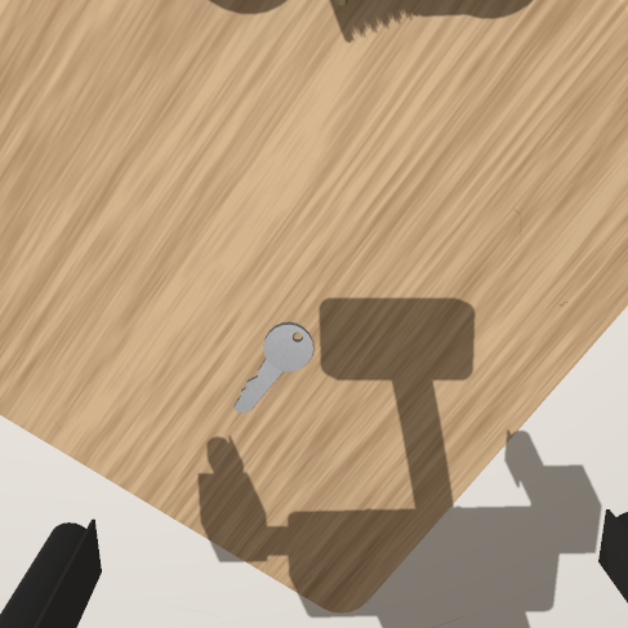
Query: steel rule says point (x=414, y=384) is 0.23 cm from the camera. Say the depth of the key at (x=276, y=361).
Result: 0.216 m
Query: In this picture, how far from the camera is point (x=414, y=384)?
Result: I think there's been a mix-up: it looks like 0.225 m, not 0.23 cm.
